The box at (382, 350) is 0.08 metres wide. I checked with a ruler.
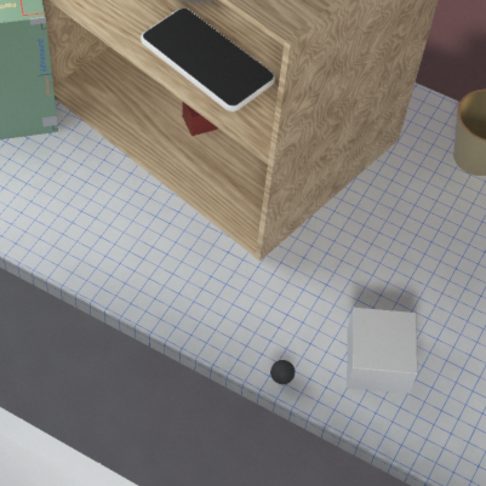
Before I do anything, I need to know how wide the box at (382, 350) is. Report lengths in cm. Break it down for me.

Physical span = 8.0 cm (given)
Answer: 8.0 cm
